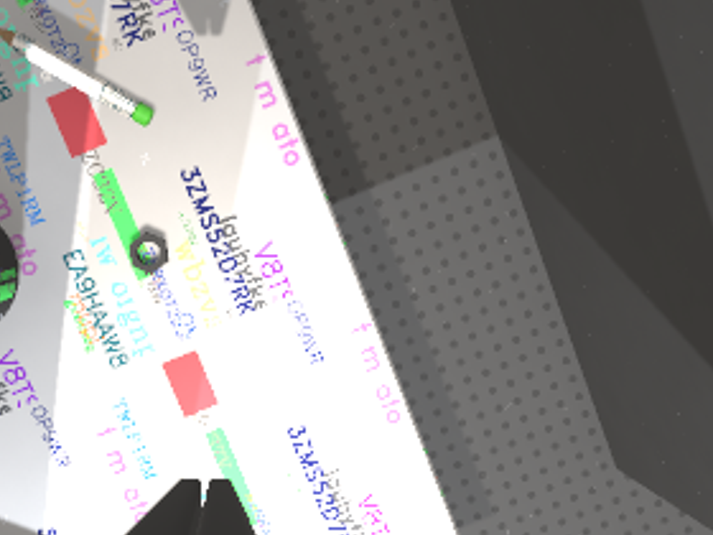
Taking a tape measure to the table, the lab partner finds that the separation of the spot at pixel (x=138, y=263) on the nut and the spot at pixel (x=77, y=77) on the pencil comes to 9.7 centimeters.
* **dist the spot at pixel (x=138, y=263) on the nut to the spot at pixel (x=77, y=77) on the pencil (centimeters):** 9.7
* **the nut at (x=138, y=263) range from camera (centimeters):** 42.2
